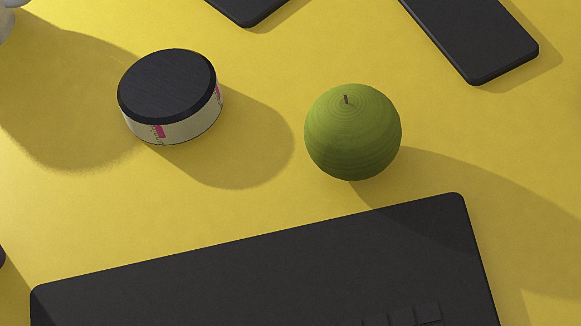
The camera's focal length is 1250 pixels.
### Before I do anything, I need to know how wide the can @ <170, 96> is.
8.3 cm

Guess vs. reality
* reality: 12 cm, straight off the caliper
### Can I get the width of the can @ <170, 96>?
12 cm

